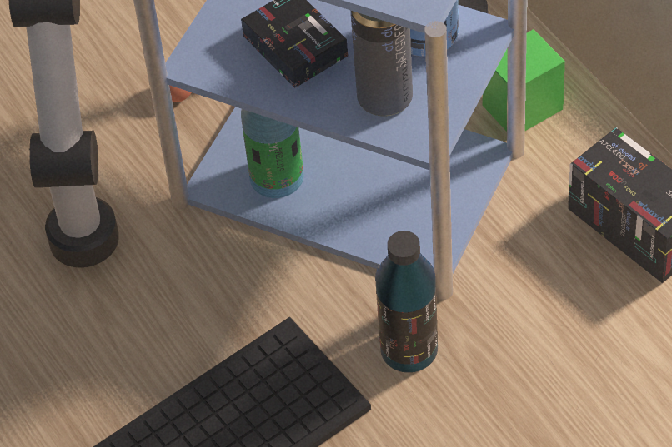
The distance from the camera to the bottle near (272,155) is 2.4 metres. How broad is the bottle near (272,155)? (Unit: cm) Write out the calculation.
Depth ≈ 240.0 cm, as given
Opposite edges: (246, 155), (300, 149)
Apparent span = sqrt((300 - 246)^2 + (155 - 149)^2) = 54 px
Focal length ≈ 2210 px
Physical span = depth * apparent span / focal length = 240.0 * 54 / 2210 = 5.9 cm
